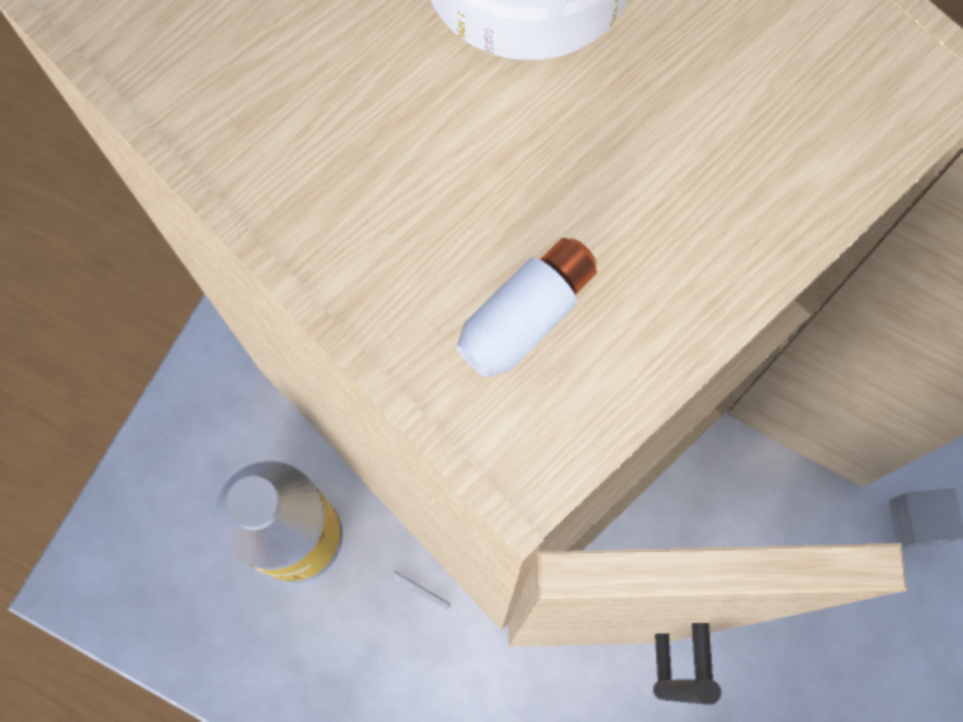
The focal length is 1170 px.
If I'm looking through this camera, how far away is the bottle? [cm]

70.3 cm

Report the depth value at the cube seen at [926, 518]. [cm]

81.4 cm

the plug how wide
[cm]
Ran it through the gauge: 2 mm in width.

That 2 mm doesn't fit this picture. I'd estimate 2 cm.

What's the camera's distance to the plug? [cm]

35.2 cm

